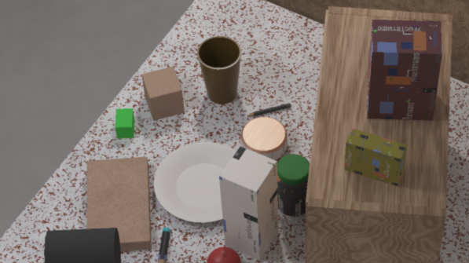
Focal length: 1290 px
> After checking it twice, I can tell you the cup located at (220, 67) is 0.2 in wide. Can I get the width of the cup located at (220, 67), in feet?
Roughly 0.2 ft. The 0.2 in figure must have the wrong number or unit.
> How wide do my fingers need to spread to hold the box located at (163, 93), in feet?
0.2 ft or so.
